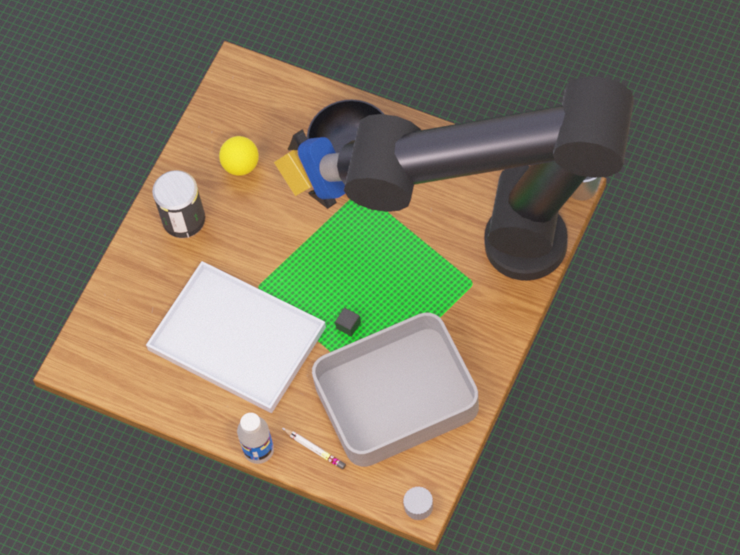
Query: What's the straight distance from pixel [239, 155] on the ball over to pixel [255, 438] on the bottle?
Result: Approximately 0.53 m.
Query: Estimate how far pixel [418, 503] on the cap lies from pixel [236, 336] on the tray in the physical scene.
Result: About 0.43 m, straight-line.
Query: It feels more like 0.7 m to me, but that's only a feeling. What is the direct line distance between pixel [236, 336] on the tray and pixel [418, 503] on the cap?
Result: About 0.43 m, straight-line.
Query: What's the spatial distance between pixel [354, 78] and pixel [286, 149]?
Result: About 1.16 m apart.
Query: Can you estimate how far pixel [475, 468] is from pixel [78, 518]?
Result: I get 0.82 m.
